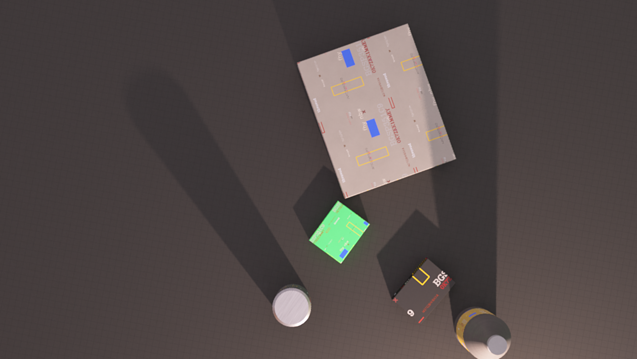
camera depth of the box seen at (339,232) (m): 2.4
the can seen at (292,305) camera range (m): 2.3
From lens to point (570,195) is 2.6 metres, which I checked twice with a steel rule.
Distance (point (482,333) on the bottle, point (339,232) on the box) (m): 0.4
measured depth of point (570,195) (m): 2.6
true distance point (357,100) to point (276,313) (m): 0.4
